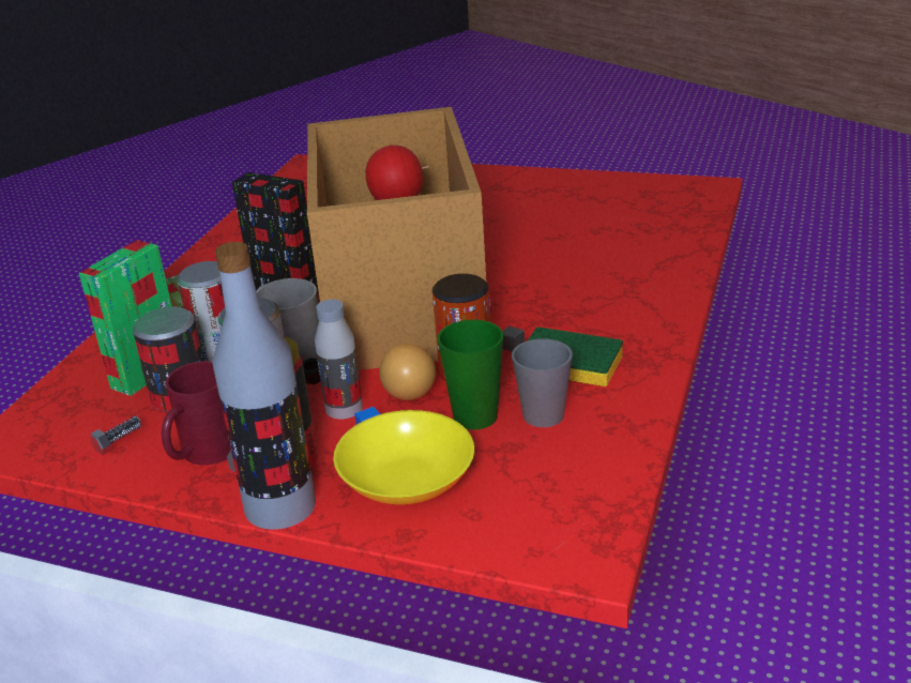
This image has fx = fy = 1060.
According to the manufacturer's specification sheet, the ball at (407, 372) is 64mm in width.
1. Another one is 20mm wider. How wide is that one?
84mm
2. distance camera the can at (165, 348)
1236mm
